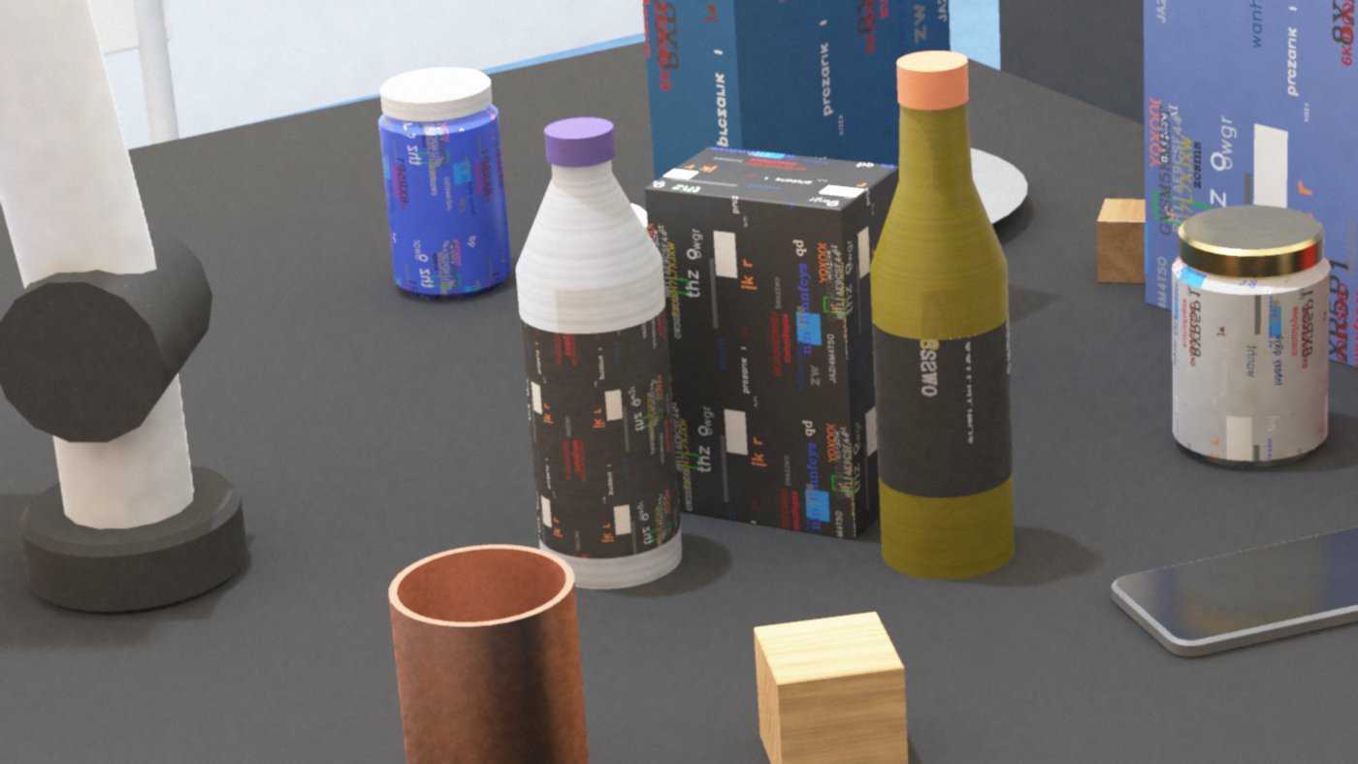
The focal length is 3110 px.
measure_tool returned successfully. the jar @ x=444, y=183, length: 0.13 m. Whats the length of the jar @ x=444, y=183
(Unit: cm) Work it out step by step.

Physical span ≈ 13.0 cm, as given
There's nothing to calculate: the length is 13.0 cm.
